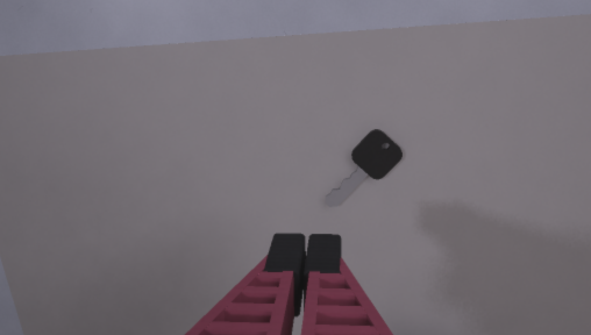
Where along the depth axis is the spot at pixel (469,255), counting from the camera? Approx. 10.3 inches
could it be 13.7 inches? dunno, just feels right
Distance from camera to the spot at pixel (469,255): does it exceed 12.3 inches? No
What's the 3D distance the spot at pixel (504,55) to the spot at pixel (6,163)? Approx. 10.8 inches
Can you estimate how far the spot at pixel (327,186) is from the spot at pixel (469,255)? Approx. 3.5 inches
